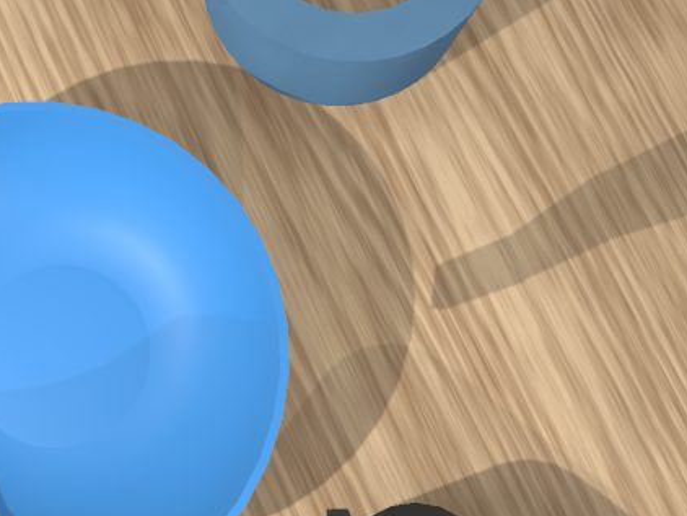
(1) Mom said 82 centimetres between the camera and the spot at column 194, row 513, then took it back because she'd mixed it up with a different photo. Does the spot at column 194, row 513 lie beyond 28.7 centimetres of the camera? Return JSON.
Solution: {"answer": false}
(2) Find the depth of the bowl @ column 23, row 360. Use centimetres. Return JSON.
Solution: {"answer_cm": 26.8}
